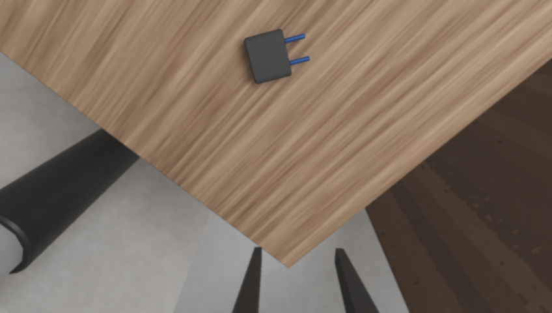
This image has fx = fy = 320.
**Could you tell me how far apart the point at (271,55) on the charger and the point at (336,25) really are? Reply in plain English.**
Going straight from the point at (271,55) on the charger to the point at (336,25) covers 0.062 m.

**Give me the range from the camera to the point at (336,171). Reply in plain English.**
The distance between the lens and the point at (336,171) is 0.33 m.

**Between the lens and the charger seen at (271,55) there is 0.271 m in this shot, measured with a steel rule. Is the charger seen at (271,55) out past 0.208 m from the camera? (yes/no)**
yes

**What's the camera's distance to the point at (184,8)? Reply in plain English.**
The range from the camera to the point at (184,8) is 0.271 m.

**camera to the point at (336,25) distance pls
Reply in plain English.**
Relative to the camera, the point at (336,25) sits at a depth of 0.273 m.

